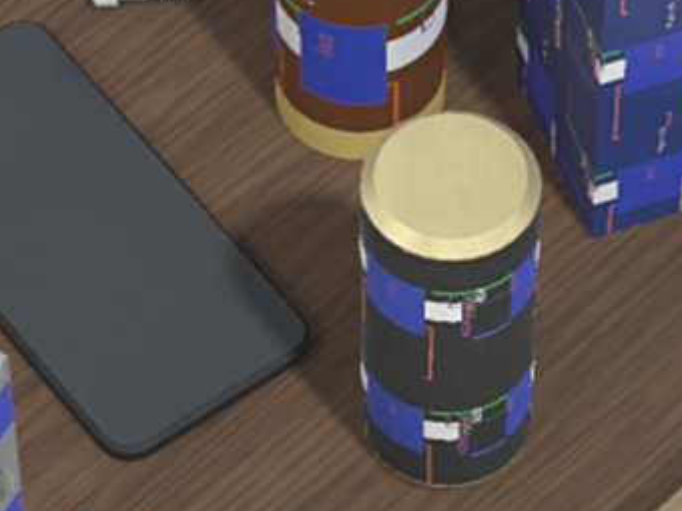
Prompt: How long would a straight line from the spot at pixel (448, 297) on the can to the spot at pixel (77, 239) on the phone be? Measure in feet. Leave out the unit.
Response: 0.6

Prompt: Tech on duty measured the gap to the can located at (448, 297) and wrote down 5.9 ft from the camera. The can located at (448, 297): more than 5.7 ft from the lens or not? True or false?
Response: True

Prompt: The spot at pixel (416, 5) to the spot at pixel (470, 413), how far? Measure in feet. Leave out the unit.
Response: 0.5

